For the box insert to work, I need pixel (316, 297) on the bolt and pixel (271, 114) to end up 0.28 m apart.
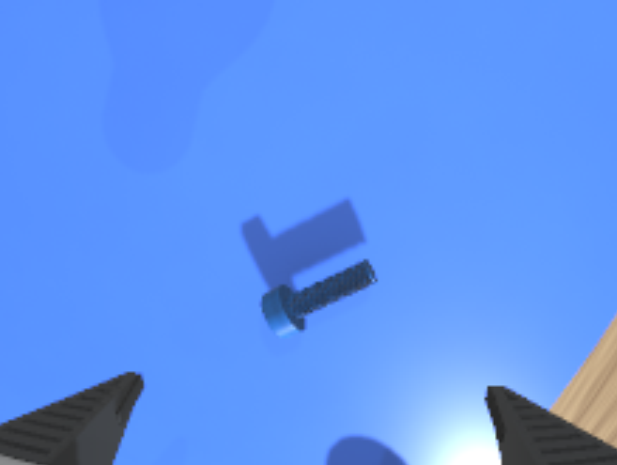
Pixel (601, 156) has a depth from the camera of 0.162 m.
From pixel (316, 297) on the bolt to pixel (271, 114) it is 0.066 m.
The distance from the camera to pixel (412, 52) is 0.157 m.
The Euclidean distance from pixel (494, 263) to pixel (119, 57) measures 0.16 m.
